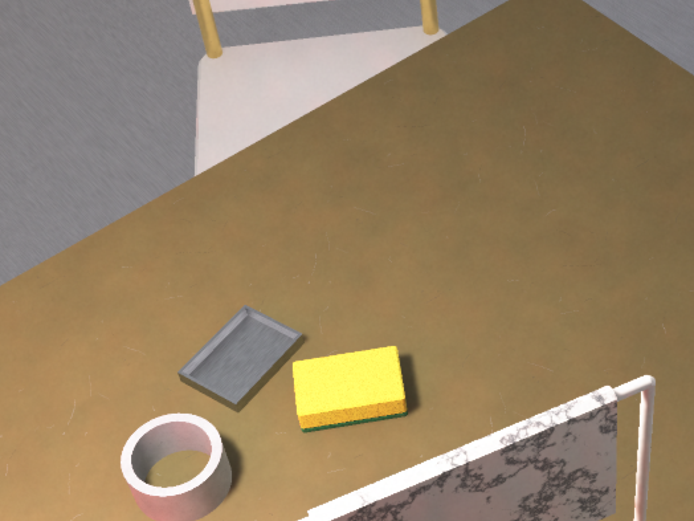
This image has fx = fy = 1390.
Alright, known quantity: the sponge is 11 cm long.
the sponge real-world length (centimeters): 11
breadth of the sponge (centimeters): 8
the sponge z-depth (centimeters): 143
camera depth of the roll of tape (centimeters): 142
